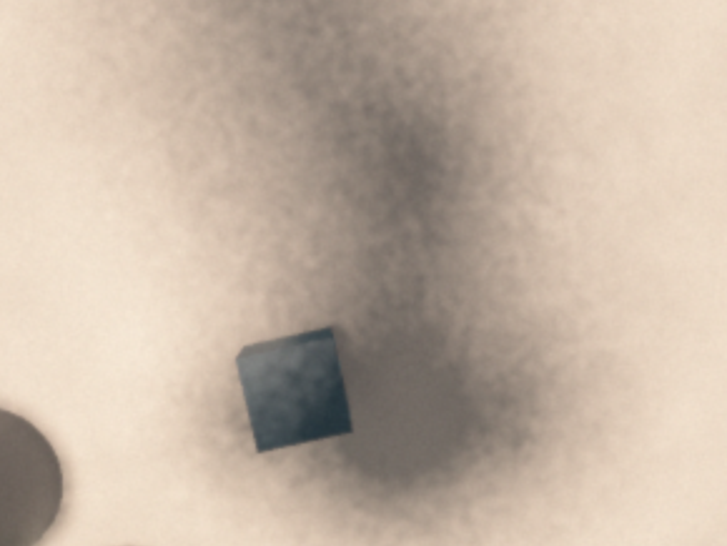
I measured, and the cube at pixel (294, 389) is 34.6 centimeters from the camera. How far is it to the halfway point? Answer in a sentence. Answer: That comes to 17.3 centimeters.
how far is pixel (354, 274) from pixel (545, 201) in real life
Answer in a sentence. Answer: Going straight from pixel (545, 201) to pixel (354, 274) covers 8.7 centimeters.
